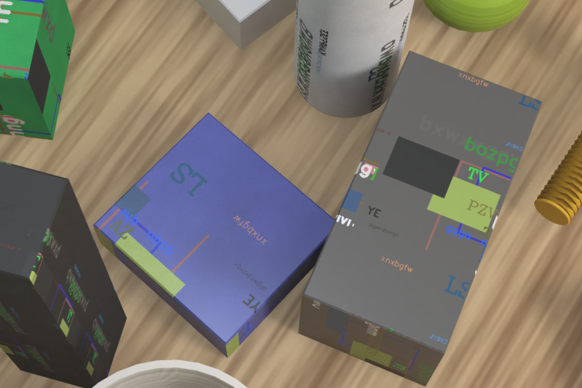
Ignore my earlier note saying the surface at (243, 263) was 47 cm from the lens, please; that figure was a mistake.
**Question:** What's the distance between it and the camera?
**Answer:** 57.2 cm

